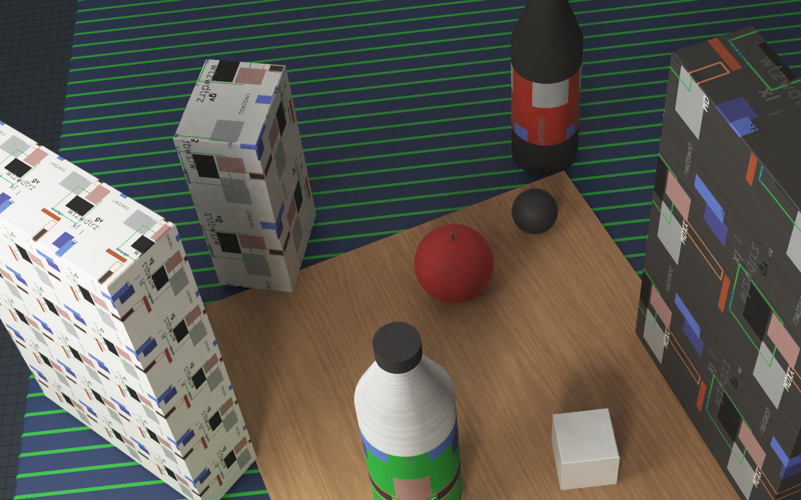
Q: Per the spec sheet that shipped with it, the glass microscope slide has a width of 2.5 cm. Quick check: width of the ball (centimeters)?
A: 3.9 cm
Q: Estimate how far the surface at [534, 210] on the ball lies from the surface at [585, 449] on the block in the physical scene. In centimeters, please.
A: 23.3 cm
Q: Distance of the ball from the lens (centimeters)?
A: 102.9 cm
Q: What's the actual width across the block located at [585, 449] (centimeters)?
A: 4.5 cm
